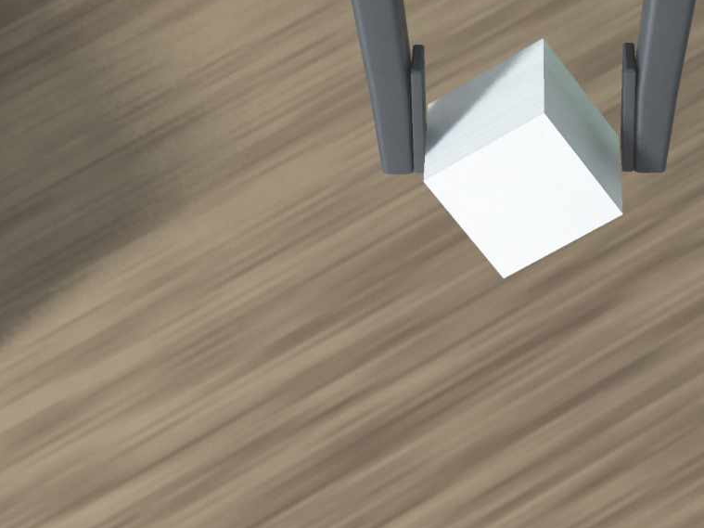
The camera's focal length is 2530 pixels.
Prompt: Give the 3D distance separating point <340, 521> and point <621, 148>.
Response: 13.3 inches

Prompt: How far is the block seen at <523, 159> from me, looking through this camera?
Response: 19.9 inches

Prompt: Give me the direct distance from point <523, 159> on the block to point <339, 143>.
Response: 15 inches

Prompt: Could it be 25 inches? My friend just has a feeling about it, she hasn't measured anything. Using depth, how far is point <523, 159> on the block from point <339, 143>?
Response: 15 inches

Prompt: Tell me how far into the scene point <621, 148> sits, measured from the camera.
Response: 20.4 inches

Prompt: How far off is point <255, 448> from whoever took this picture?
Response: 33.1 inches

